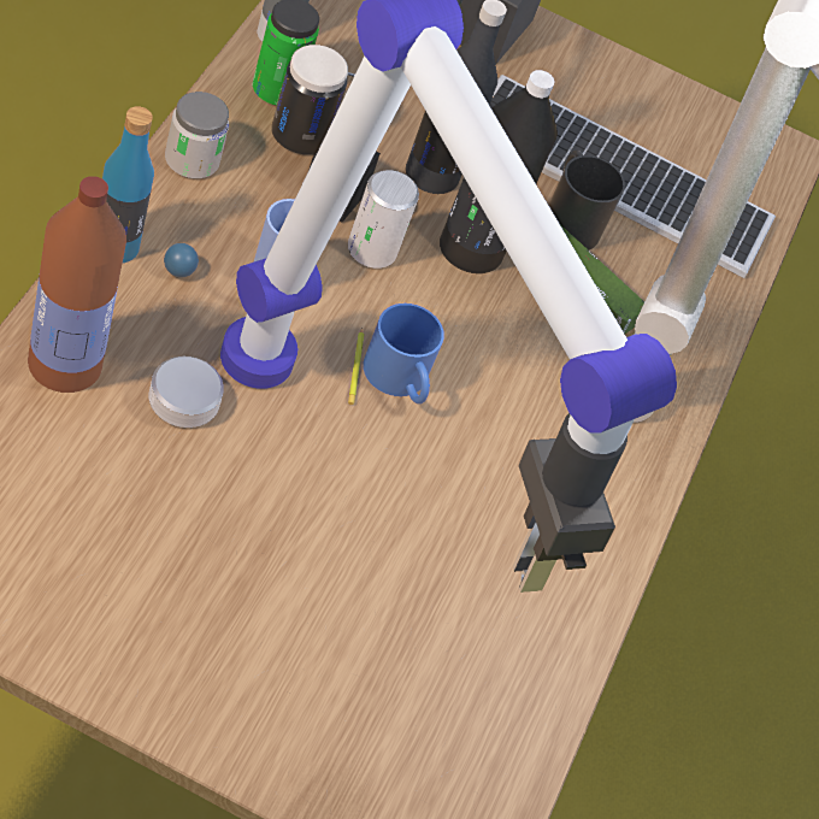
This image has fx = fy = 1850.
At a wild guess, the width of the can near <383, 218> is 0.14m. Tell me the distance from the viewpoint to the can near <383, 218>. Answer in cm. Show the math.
Actual size ≈ 6.5 cm
Edge pixels: (358, 211), (407, 227)
Apparent size = √((407 − 358)² + (227 − 211)²) = 52 px
Depth = focal length × actual size / apparent size = 1850 × 6.5 / 52 = 231.2 cm
